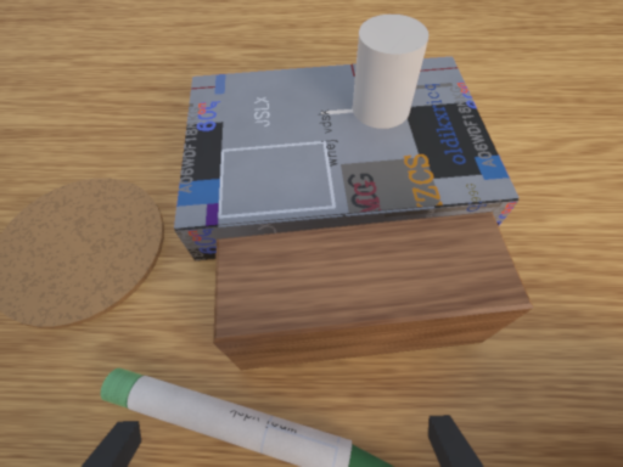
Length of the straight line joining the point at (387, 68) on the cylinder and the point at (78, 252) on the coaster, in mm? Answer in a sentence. It comes to 198 millimetres.
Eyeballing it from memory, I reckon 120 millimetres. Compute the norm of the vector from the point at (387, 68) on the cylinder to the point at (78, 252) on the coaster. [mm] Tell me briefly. Just about 198 millimetres.
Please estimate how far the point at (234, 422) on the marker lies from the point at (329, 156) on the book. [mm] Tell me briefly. Somewhere around 139 millimetres.
